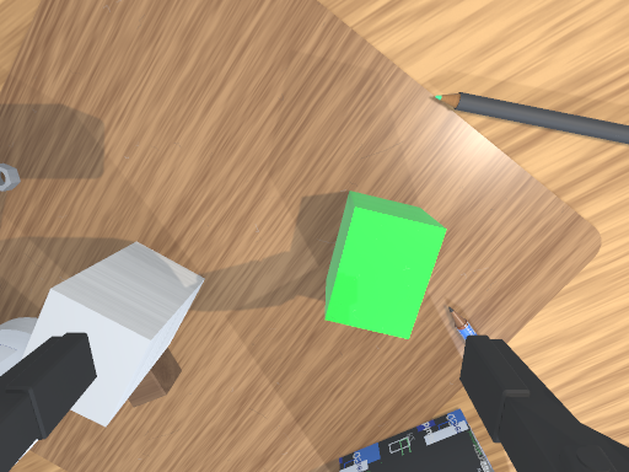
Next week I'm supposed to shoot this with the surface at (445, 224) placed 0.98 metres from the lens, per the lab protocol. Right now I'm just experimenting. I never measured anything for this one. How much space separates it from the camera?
~0.202 metres
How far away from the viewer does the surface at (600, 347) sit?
~0.218 metres
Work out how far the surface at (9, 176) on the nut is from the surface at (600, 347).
~0.349 metres
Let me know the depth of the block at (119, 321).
~0.151 metres
